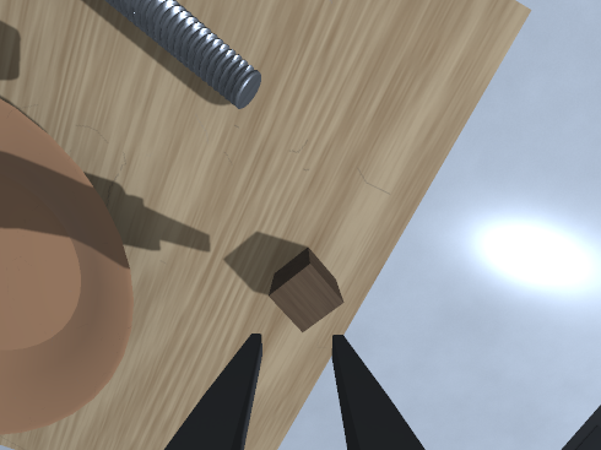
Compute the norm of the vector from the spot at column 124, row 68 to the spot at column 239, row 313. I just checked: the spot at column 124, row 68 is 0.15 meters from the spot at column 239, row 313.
0.15 meters.
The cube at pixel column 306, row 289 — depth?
Approx. 0.117 meters.
